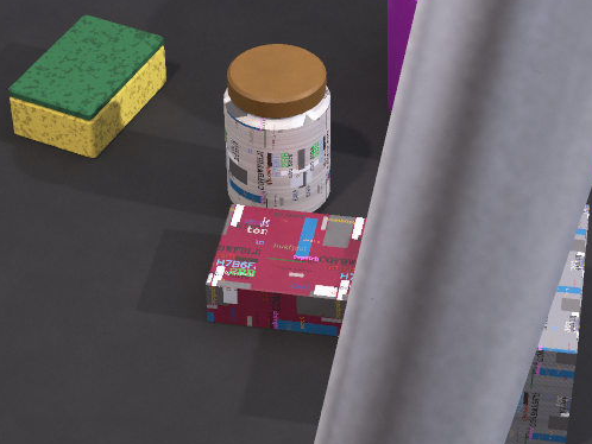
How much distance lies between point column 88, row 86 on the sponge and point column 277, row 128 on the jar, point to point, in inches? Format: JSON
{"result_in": 6.5}

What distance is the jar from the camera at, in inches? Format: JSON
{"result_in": 45.1}

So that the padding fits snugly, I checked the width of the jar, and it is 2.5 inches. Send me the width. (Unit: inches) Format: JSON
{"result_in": 2.5}

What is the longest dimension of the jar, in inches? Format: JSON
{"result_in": 3.9}

